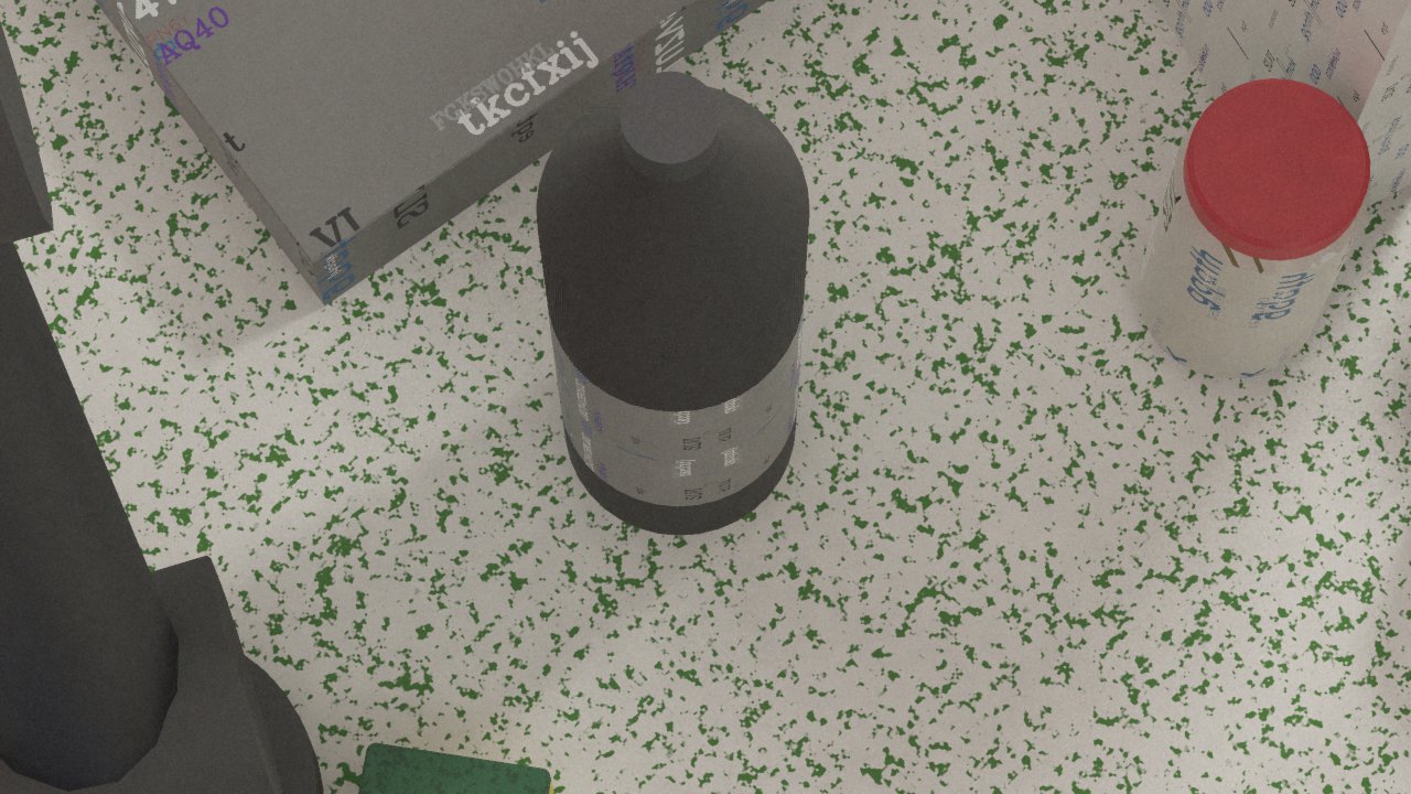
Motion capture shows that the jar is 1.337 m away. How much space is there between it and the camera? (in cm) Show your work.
Depth = 133.7 cm (given)
There's nothing to calculate: the depth is 133.7 cm.
